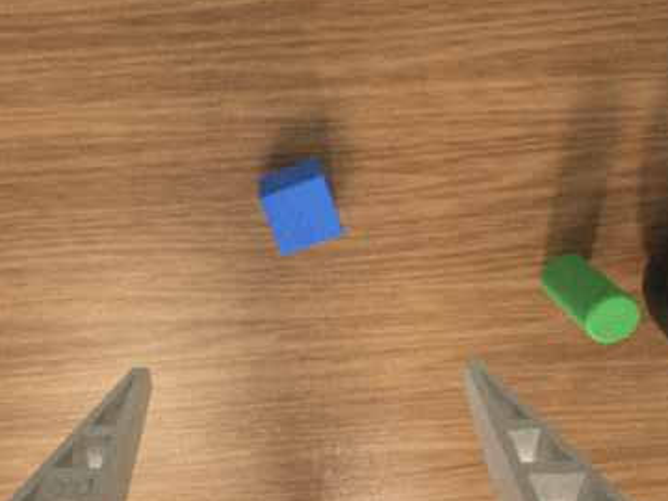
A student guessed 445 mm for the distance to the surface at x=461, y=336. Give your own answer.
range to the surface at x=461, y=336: 314 mm.
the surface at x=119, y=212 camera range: 262 mm.
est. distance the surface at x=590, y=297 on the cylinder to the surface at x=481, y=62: 114 mm.
